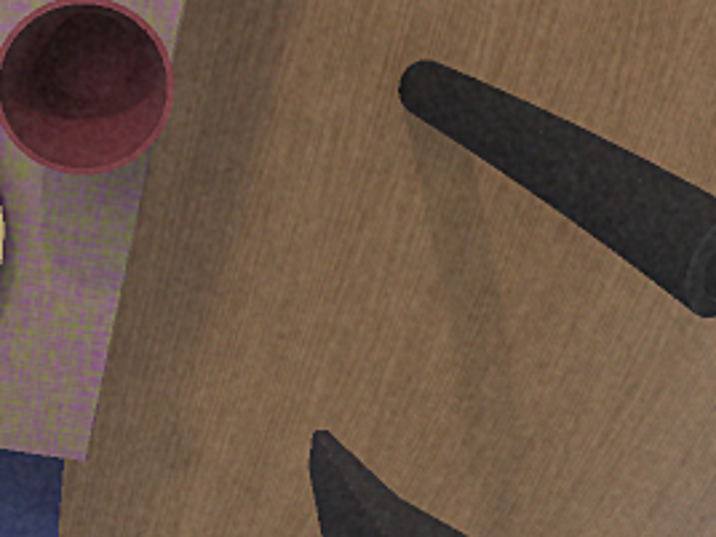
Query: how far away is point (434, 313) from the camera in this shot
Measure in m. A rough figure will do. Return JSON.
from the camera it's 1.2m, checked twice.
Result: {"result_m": 1.2}
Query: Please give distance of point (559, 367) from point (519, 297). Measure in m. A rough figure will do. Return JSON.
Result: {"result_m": 0.19}
